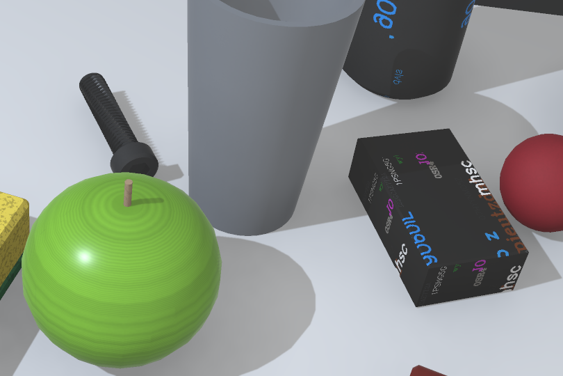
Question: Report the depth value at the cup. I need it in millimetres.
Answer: Approx. 370 mm

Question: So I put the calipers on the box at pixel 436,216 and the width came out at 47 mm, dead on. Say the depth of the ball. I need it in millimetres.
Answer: Approx. 415 mm

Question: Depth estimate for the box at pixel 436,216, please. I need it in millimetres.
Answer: Approx. 403 mm

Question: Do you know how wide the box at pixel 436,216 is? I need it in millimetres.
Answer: 47 mm

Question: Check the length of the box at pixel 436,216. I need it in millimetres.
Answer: Approx. 75 mm

